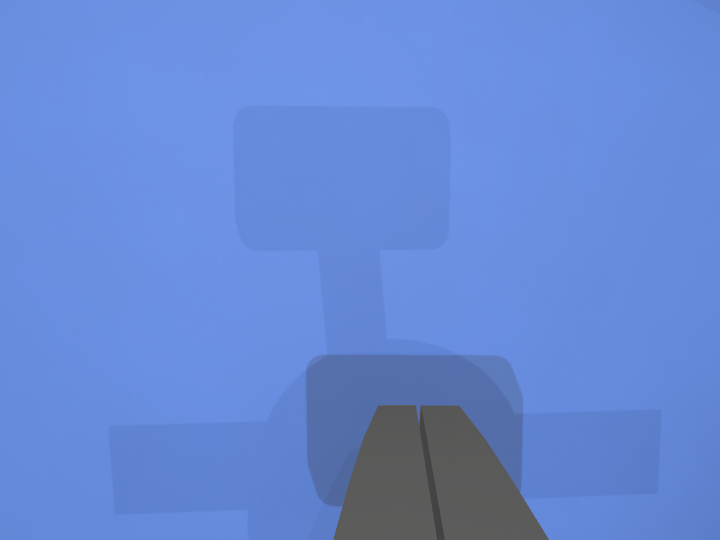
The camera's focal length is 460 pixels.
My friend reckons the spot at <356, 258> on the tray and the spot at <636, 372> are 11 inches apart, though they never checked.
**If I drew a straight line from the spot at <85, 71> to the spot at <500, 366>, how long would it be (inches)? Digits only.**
4.7

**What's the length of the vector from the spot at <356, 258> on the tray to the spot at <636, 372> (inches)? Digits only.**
3

